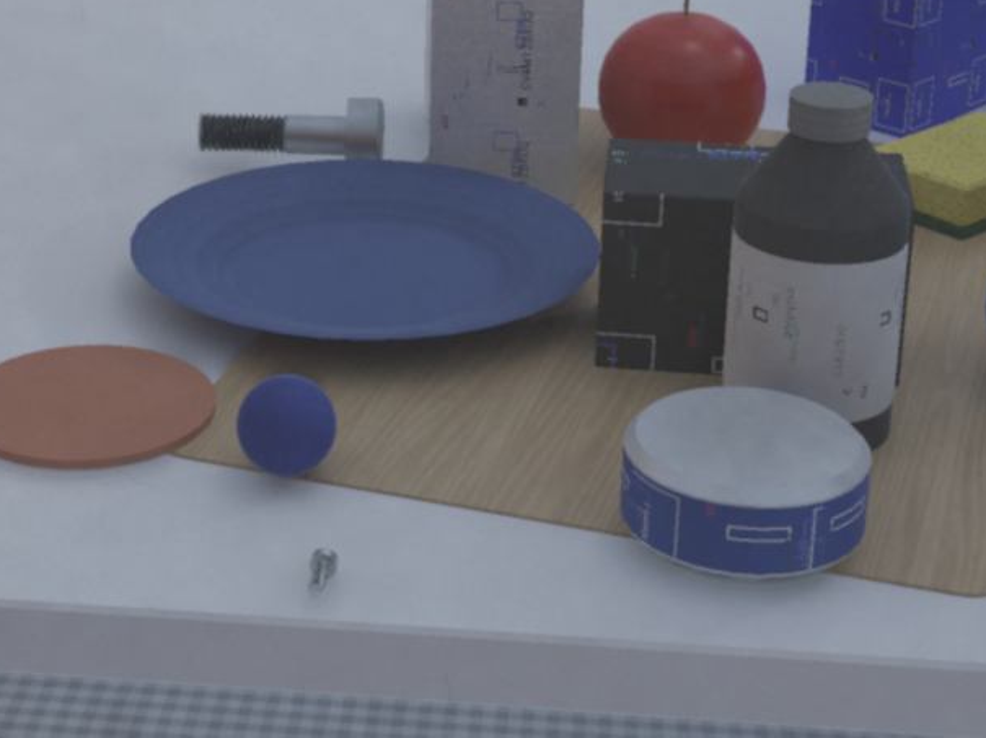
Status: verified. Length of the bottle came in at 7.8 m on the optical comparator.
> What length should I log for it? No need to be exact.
That 7.8 m doesn't fit this picture. I'd estimate 0.12 m.
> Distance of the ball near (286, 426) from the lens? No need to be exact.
0.82 m
